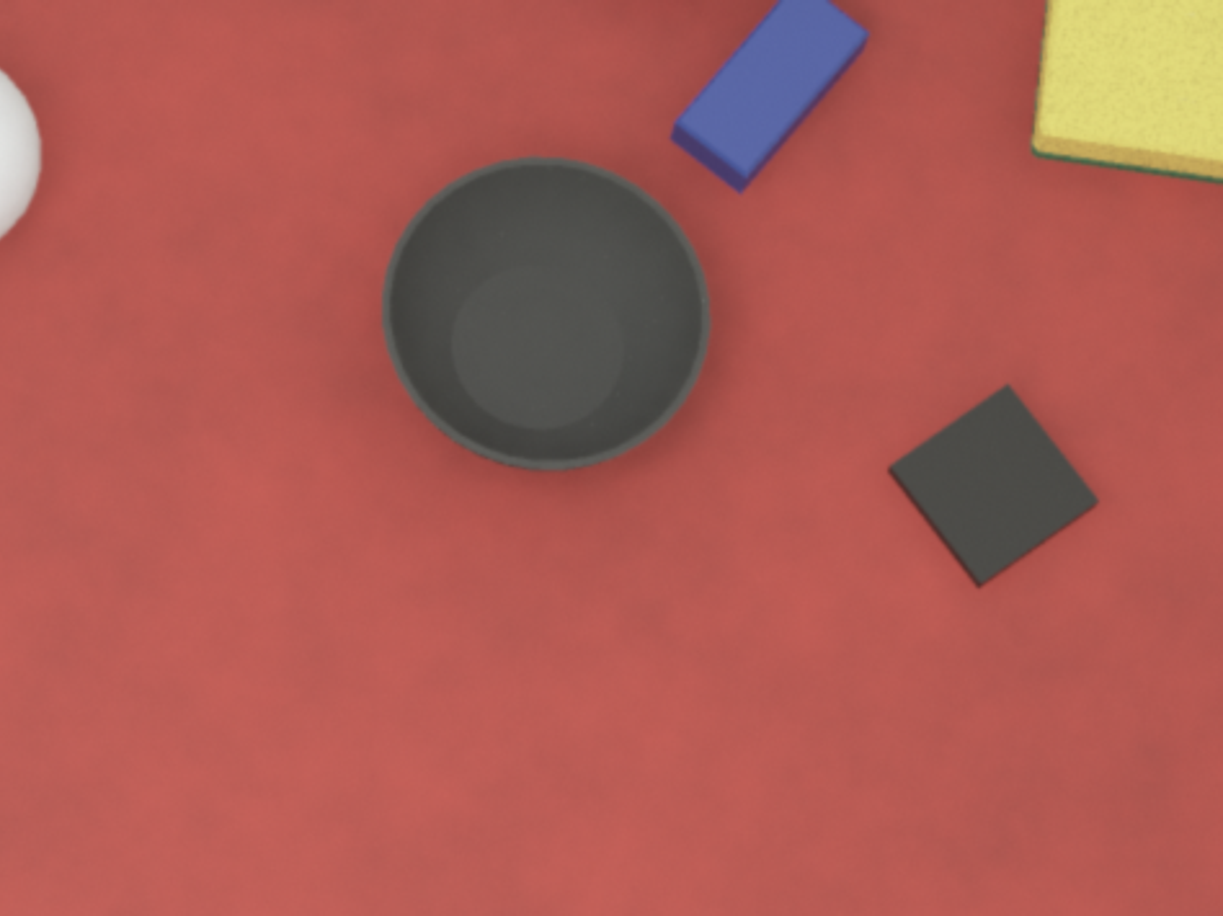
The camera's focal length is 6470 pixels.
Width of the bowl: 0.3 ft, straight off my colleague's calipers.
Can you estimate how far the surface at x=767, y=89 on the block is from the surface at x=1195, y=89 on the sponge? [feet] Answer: 0.4 ft
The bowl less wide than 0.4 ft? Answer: Yes
